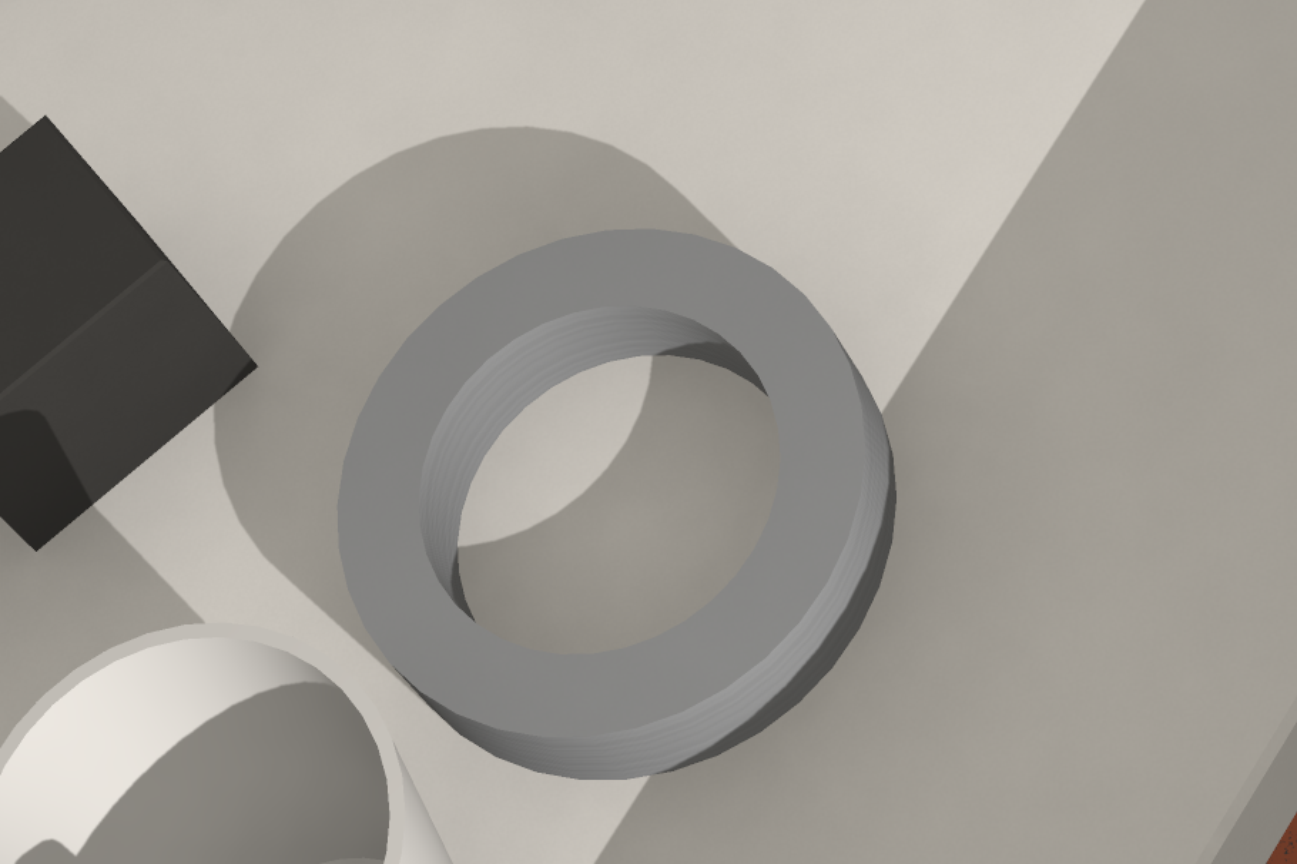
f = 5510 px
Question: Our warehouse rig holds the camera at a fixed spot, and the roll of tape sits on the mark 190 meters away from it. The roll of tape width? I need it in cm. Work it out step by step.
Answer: 190 meters can't be right, so I'll go by the picture.
Depth ≈ 109.8 cm
Opposite edges: (397, 670), (838, 339)
Size in pixels = √((838 − 397)² + (670 − 339)²) = 551 px
Actual size = depth × size in pixels ÷ focal length = 109.8 × 551 ÷ 5510 = 11.0 cm
